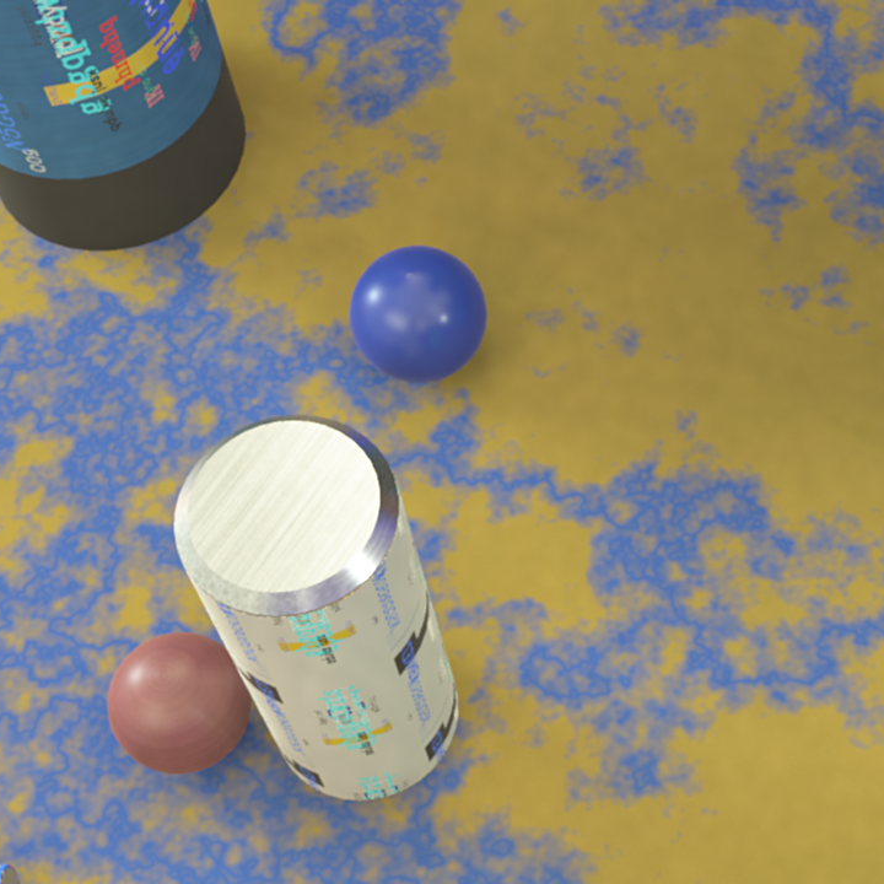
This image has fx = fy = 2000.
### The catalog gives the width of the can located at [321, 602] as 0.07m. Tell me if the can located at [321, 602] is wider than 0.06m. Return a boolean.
true

